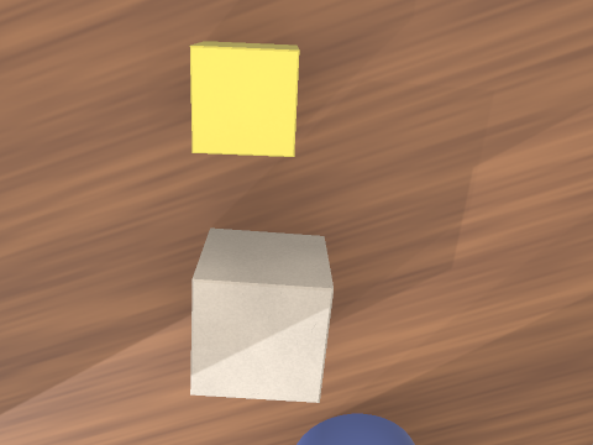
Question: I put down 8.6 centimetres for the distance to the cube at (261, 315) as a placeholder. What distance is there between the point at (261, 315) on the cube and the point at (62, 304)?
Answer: 8.6 centimetres.

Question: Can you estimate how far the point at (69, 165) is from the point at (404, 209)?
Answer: 11.3 centimetres.

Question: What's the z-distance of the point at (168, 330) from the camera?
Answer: 19.7 centimetres.

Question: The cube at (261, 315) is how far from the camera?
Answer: 15 centimetres.

